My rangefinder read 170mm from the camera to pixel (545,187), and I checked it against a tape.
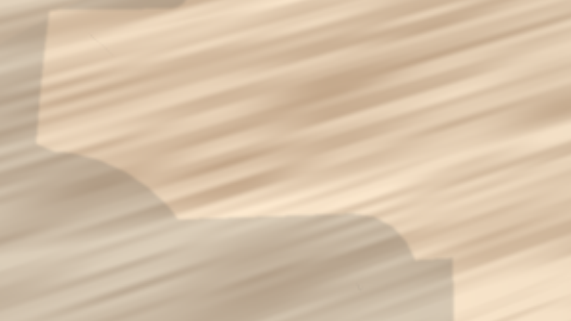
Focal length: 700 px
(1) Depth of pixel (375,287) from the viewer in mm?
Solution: 161mm
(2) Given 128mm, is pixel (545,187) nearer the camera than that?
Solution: no
